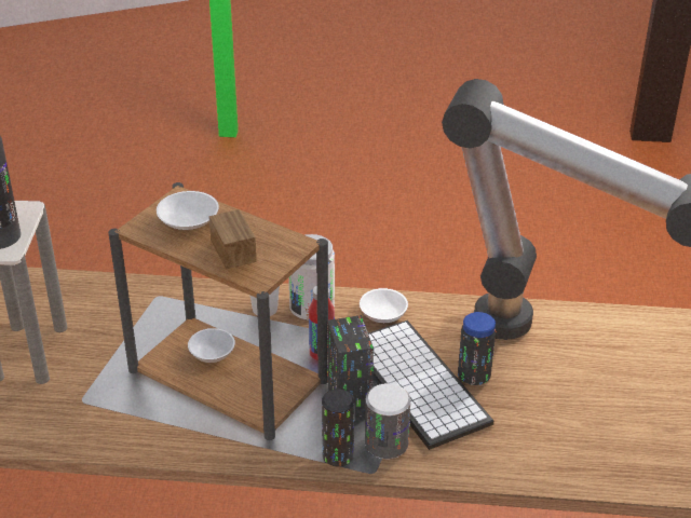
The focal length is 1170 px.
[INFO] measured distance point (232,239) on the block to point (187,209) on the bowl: 18 cm
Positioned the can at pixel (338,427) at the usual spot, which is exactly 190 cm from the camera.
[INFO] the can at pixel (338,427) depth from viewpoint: 190 cm
